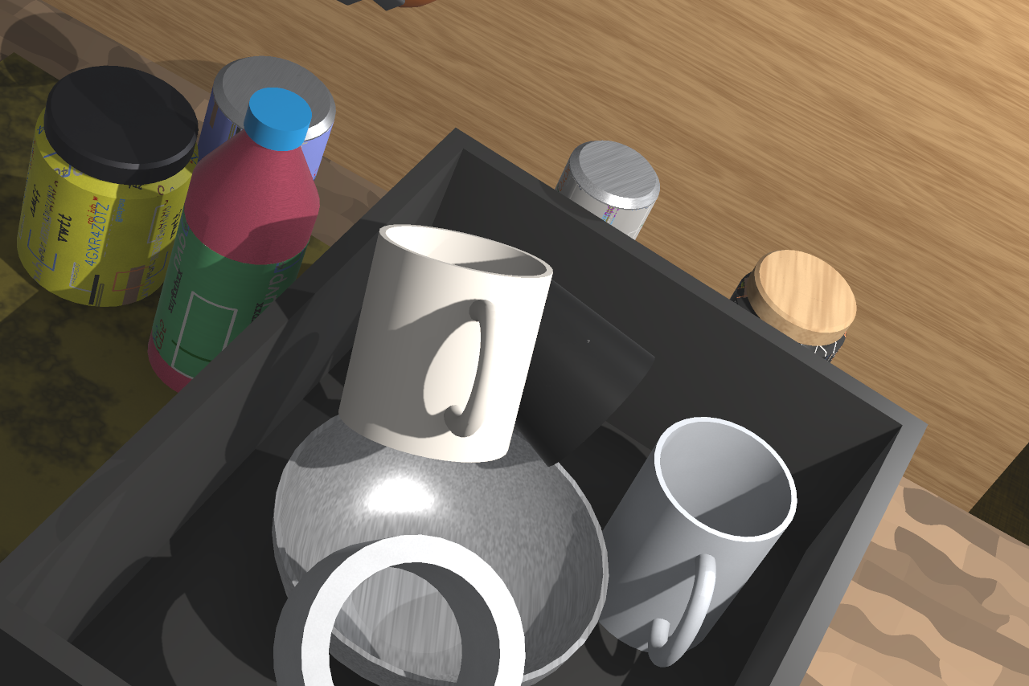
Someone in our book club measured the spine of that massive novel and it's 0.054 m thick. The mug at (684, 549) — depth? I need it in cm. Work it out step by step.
Real size ≈ 7.4 cm
Edge pixels: (626, 492), (746, 580)
Size in the image = √((746 − 626)² + (580 − 492)²) = 149 px
Focal length ≈ 1740 px
Depth = focal length × real size ÷ size in the image = 1740 × 7.4 ÷ 149 = 86.4 cm
